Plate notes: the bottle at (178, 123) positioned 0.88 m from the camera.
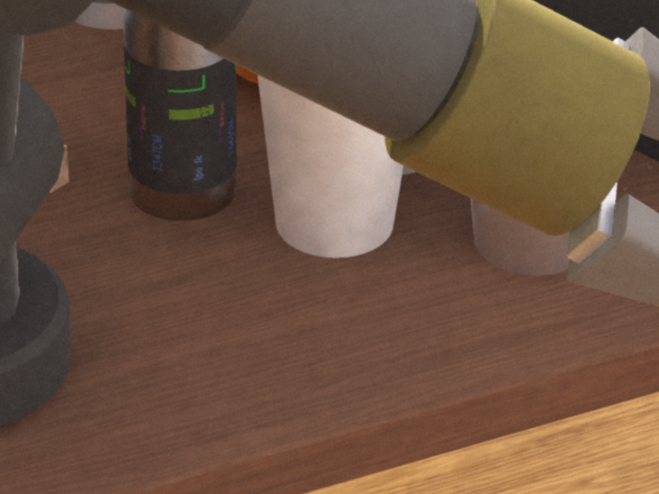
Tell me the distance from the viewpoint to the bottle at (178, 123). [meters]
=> 0.88 m.
